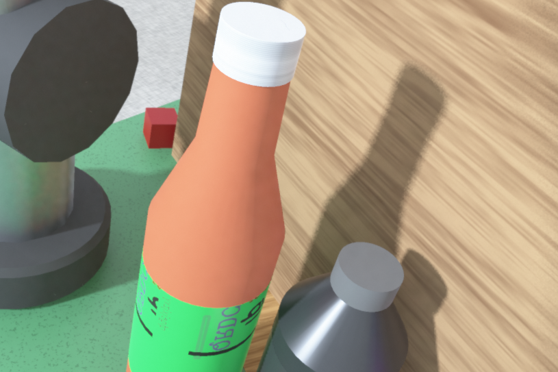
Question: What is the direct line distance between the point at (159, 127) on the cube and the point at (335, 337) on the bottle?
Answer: 11.7 inches

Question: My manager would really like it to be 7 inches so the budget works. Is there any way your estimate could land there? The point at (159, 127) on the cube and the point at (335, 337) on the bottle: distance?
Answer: 11.7 inches

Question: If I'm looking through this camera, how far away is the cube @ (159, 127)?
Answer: 20.5 inches

